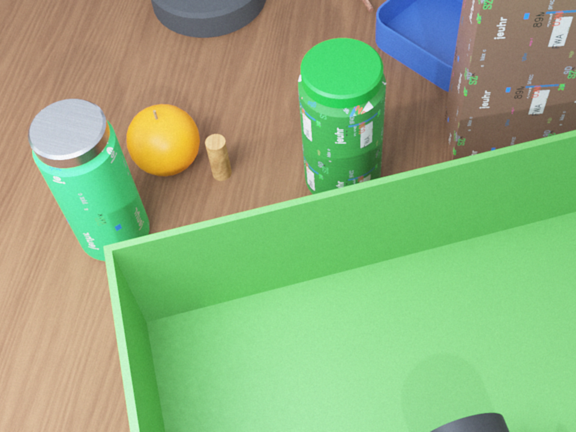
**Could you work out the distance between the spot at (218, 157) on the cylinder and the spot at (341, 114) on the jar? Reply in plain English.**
Straight-line distance, the spot at (218, 157) on the cylinder to the spot at (341, 114) on the jar: 0.15 m.

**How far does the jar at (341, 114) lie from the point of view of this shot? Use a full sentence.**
The distance between the lens and the jar at (341, 114) is 0.607 m.

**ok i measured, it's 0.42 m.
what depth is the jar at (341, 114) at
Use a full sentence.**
The distance from the camera to the jar at (341, 114) is 0.42 m.

